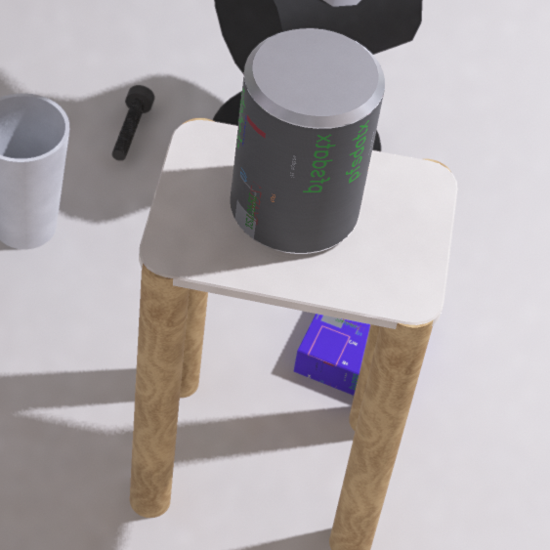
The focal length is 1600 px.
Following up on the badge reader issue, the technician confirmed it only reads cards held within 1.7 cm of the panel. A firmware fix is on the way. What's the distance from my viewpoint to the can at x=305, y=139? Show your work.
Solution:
Actual size ≈ 7.1 cm
Endpoints: (238, 133), (371, 148)
Apparent size = sqrt((371 - 238)^2 + (148 - 133)^2) = 134 px
Depth = focal length * actual size / apparent size = 1600 * 7.1 / 134 = 84.8 cm
